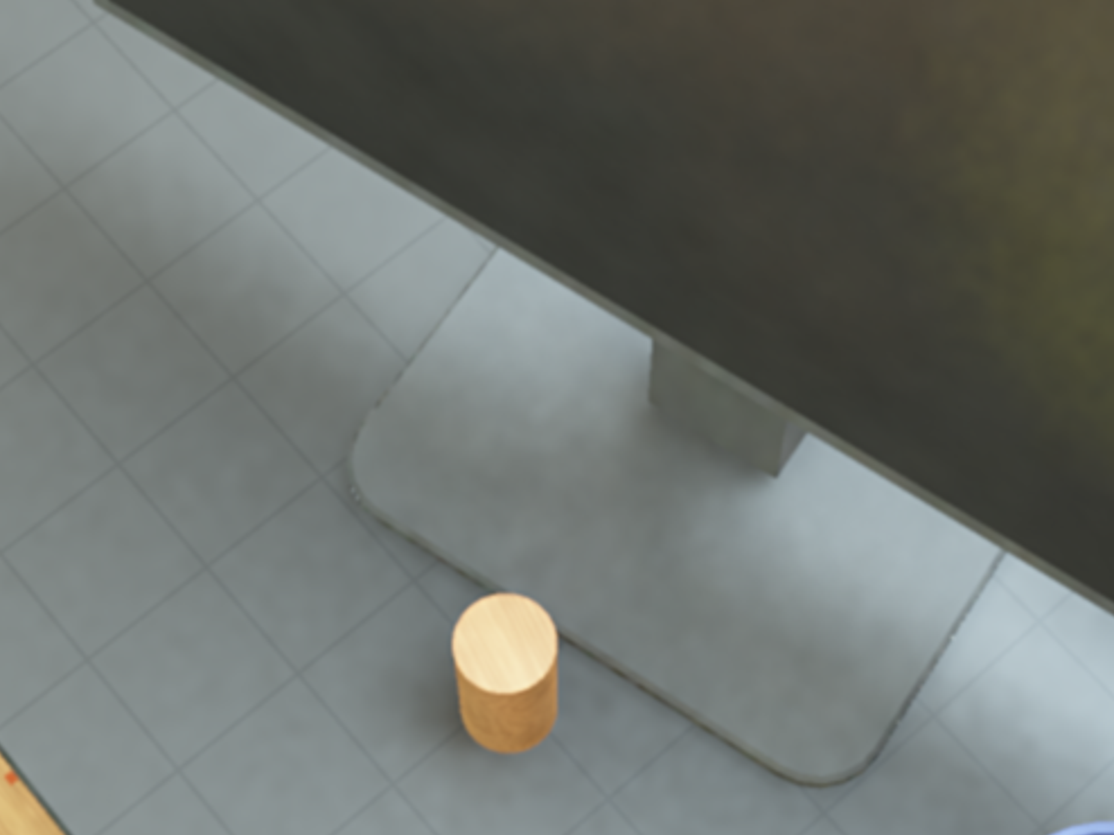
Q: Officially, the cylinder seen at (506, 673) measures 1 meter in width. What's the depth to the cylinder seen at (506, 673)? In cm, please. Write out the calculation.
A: 1 meter can't be right, so I'll go by the picture.
Physical size ≈ 3.1 cm
Edge pixels: (458, 673), (555, 673)
Apparent size = 555 - 458 = 97 px
Focal length ≈ 2620 px
Distance from the camera = focal length · physical size / apparent size = 2620 · 3.1 / 97 = 83.7 cm
